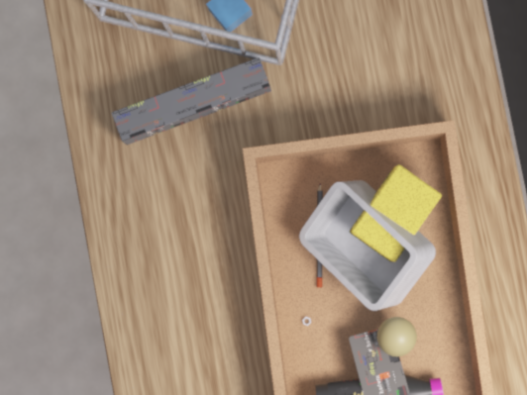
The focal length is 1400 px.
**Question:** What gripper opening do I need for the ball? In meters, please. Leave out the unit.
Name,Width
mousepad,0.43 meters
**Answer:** 0.05

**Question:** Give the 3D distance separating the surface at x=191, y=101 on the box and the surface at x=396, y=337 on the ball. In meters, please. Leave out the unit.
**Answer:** 0.38

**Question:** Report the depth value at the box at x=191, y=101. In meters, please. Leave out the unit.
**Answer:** 1.74

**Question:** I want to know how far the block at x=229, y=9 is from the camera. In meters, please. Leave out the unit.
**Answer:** 1.75

